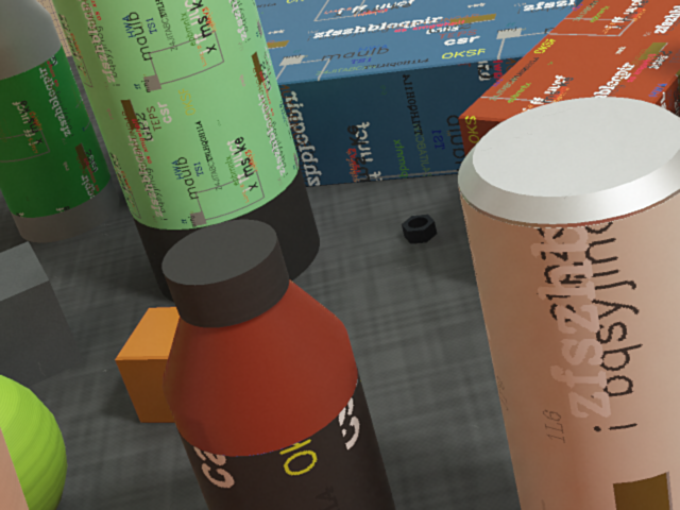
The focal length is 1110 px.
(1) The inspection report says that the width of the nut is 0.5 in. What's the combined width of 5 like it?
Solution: That would be 2.5 in.
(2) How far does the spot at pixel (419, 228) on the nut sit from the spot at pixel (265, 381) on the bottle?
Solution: Straight line: 7.5 in.
